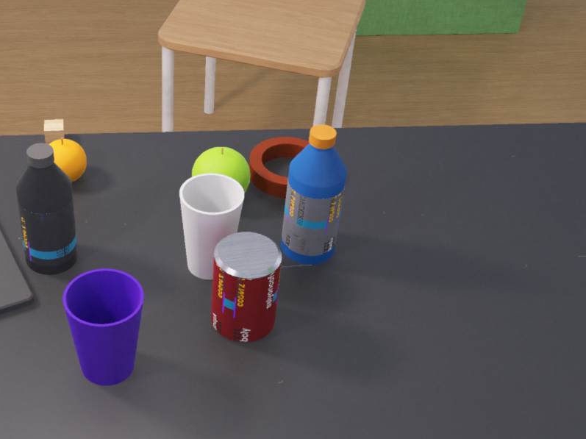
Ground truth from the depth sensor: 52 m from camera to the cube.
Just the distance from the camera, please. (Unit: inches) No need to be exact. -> 52 m can't be right. It looks like about 52 inches.
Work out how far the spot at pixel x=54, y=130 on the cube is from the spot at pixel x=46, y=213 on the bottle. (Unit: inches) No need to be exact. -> Somewhere around 11 inches.
